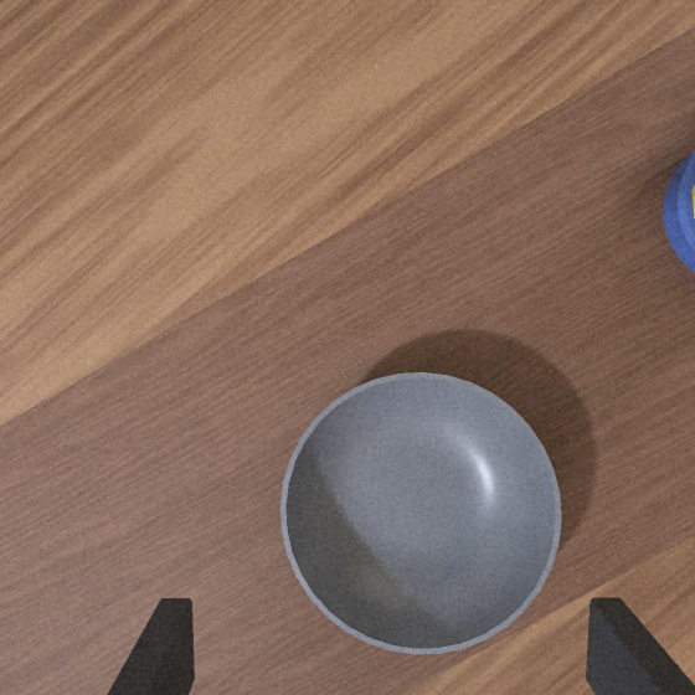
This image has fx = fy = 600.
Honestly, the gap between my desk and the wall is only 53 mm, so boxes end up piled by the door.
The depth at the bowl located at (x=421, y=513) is 344 mm.
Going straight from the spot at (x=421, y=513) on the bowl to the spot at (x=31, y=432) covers 240 mm.
